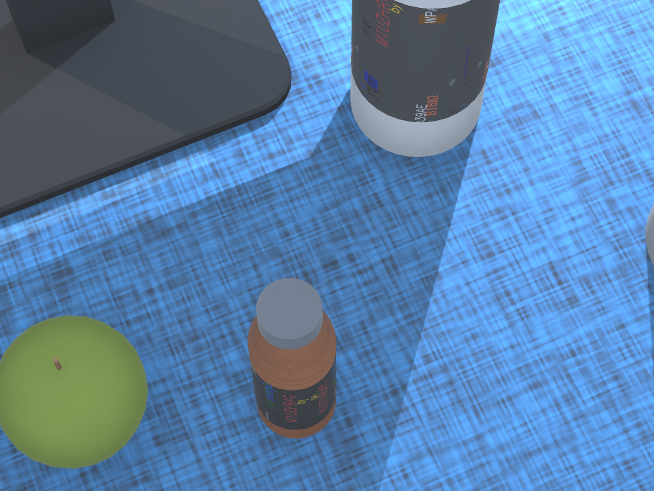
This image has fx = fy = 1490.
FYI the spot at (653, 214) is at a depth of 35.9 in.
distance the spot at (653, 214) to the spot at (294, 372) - 10.5 in
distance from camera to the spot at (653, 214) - 35.9 in
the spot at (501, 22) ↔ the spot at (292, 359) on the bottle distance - 13.2 in
